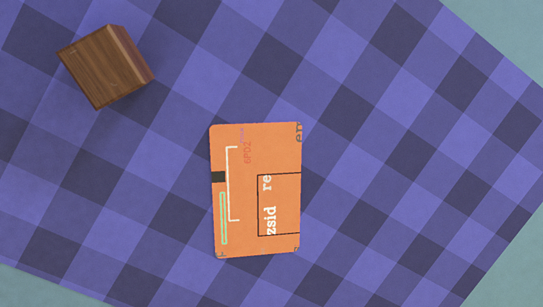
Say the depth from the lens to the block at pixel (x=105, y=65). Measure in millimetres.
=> Around 166 millimetres.
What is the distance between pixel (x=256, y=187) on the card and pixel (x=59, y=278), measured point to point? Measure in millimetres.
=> About 129 millimetres.
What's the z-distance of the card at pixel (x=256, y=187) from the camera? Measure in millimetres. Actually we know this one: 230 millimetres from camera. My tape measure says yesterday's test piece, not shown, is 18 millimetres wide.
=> No need to estimate: it's 230 millimetres.
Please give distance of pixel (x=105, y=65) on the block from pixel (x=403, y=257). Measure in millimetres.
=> 221 millimetres
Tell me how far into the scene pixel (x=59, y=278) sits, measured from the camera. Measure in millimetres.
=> Depth: 226 millimetres.
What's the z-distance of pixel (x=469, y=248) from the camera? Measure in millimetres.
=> 271 millimetres from the camera.
